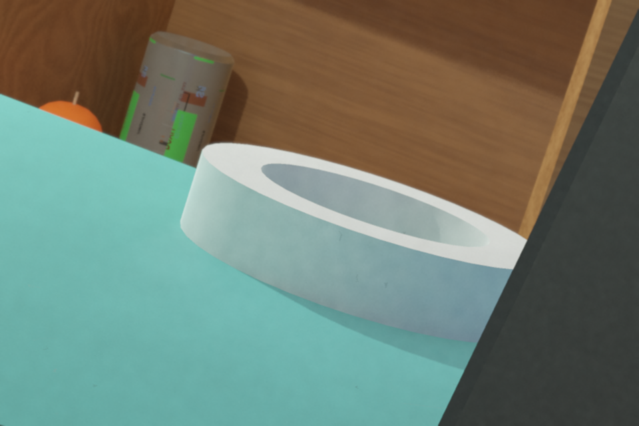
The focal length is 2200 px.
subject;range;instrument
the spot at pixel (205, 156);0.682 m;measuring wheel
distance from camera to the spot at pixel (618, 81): 0.411 m
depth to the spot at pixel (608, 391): 0.366 m
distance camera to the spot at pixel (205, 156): 0.682 m
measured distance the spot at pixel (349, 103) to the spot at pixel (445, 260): 1.238 m
